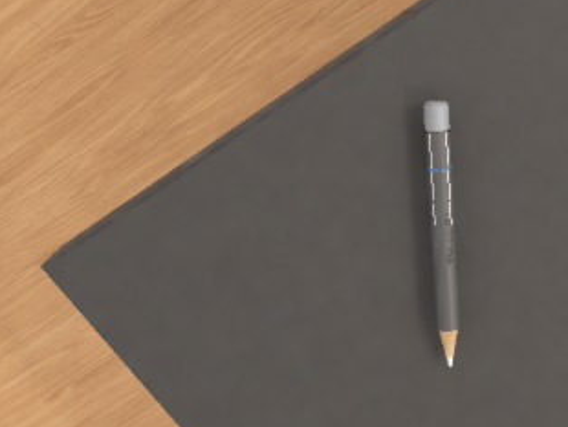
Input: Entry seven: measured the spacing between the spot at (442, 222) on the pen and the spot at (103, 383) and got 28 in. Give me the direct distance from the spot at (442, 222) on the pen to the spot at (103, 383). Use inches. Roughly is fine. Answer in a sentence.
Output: That's given as 28 in.
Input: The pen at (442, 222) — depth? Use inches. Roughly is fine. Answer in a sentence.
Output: The camera is 13 in from the pen at (442, 222).
